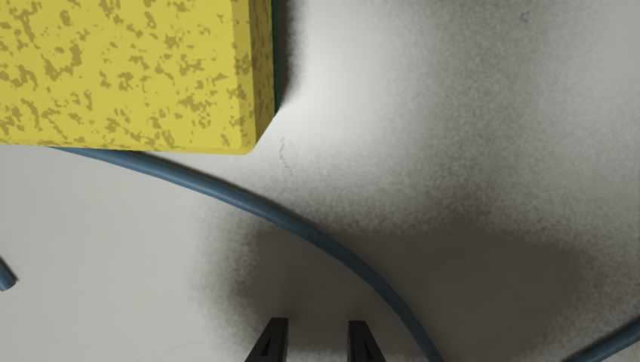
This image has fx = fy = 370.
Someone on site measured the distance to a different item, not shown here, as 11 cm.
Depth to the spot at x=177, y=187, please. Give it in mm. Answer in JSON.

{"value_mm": 99}

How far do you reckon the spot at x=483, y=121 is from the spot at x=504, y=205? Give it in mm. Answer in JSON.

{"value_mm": 24}

